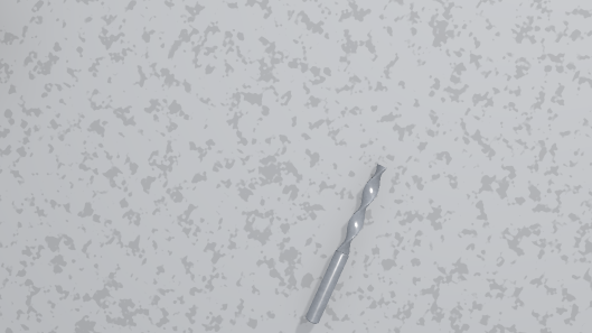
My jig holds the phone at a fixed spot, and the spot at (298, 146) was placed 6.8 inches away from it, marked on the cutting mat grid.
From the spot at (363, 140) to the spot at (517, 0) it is 2.6 inches.
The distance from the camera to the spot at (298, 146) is 6.8 inches.
